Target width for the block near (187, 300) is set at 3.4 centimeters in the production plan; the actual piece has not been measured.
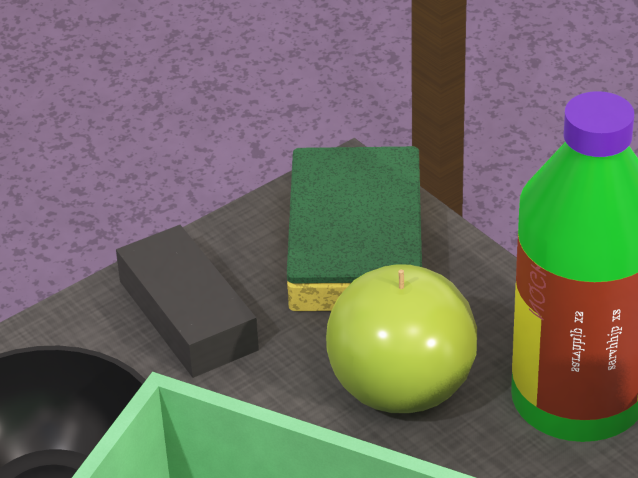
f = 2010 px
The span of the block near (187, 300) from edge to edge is 4.3 centimeters.
